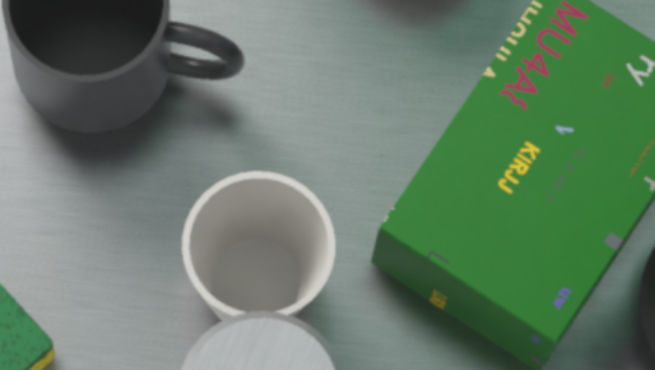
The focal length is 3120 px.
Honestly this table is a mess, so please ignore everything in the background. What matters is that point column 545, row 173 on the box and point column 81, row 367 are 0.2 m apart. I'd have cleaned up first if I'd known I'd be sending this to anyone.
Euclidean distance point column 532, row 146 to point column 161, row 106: 0.16 m
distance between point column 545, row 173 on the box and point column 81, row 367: 0.2 m
